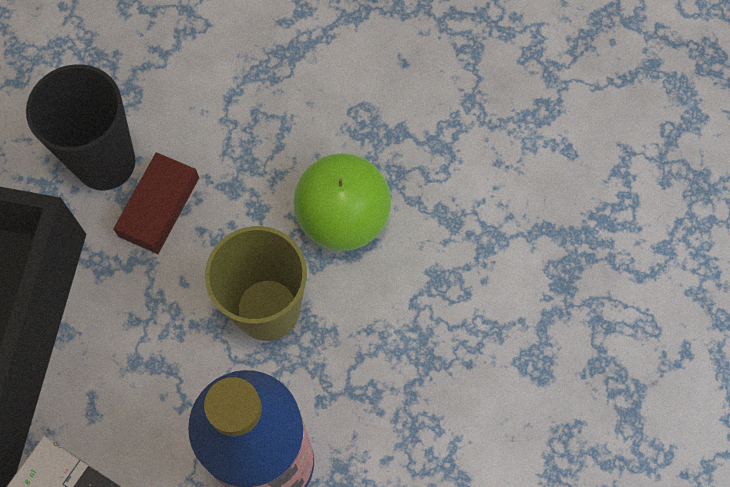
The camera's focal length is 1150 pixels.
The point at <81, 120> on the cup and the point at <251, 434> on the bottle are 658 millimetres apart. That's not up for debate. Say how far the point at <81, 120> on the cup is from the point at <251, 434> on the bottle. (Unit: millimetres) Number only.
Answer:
658
